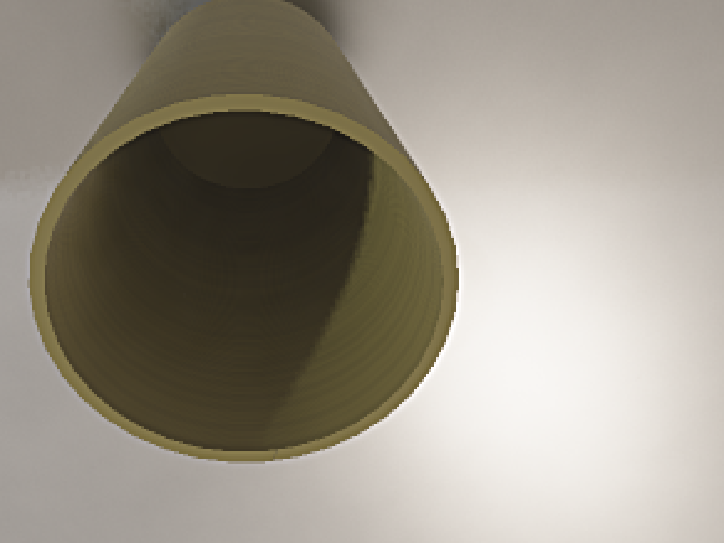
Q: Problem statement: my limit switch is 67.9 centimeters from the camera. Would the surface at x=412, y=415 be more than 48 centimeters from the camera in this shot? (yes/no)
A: no
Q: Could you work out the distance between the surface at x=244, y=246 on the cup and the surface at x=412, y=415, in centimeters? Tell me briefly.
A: Looks like 10.8 centimeters.
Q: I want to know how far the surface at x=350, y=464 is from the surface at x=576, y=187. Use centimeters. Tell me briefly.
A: Around 12.6 centimeters, point to point.
